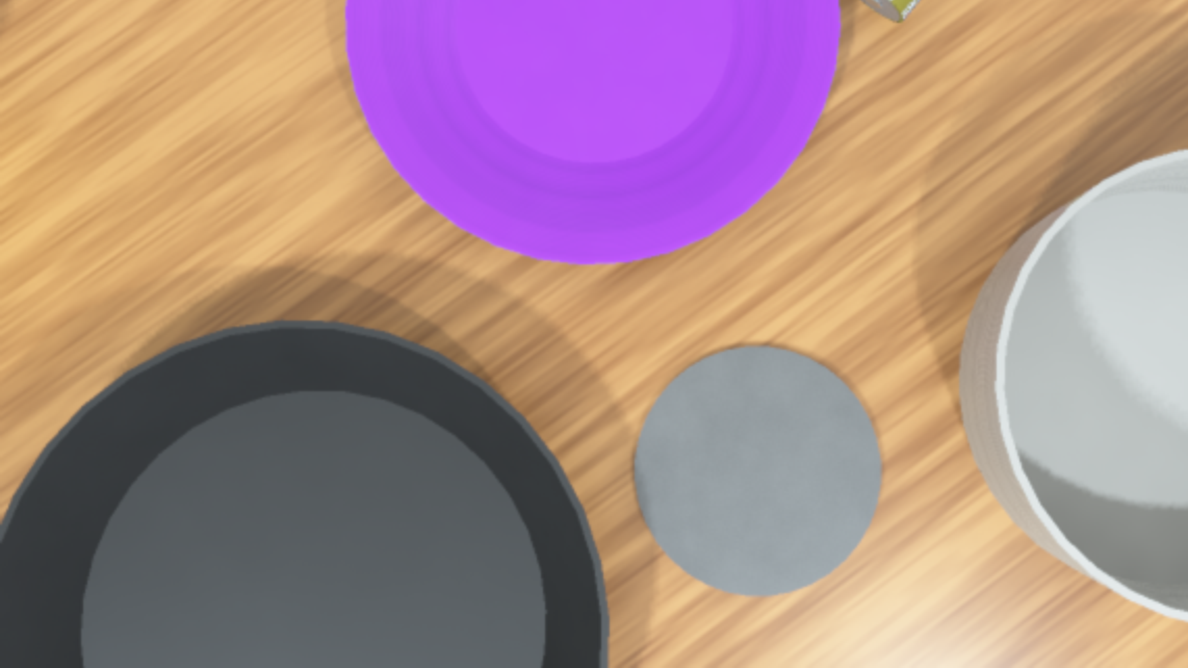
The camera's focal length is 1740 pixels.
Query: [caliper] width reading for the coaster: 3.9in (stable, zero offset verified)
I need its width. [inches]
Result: 3.9
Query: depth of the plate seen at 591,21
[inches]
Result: 28.9
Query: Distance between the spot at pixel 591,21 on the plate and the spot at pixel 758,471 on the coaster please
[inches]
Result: 7.8
